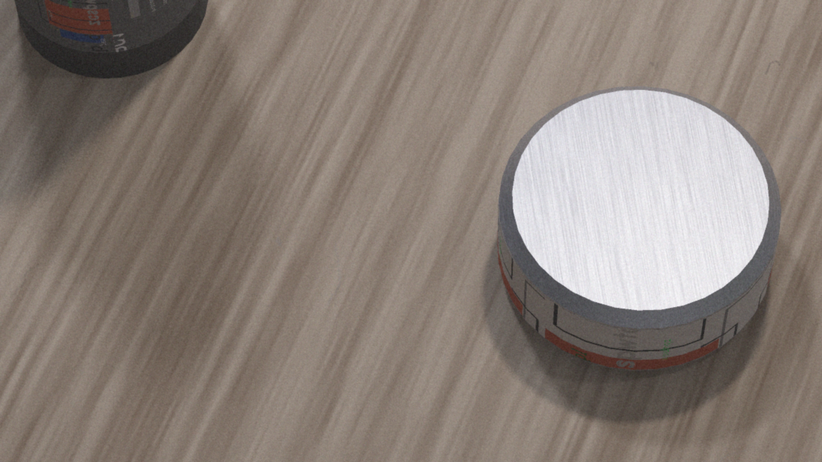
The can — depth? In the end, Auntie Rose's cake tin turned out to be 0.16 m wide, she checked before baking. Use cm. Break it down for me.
Physical span: about 8.4 cm
Opposite edges: (497, 211), (776, 245)
Apparent span = sqrt((776 - 497)^2 + (245 - 211)^2) = 281 px
Focal length: about 2840 px
Distance = focal length * physical span / apparent span = 2840 * 8.4 / 281 = 84.9 cm
